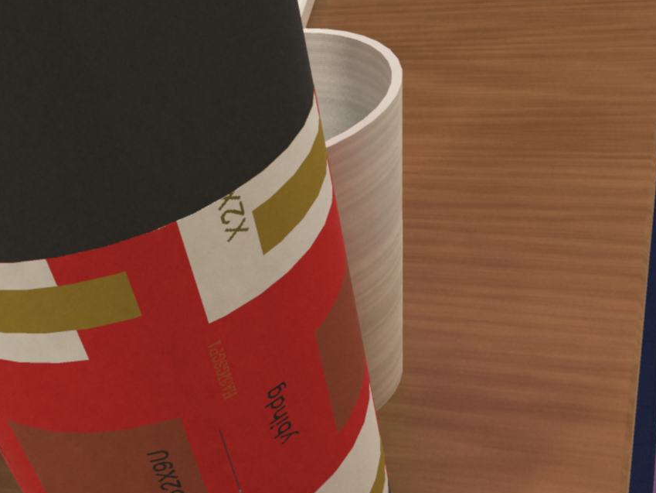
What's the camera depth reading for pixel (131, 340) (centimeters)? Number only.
16.4
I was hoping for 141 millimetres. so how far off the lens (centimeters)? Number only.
16.4
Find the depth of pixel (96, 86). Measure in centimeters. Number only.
13.9
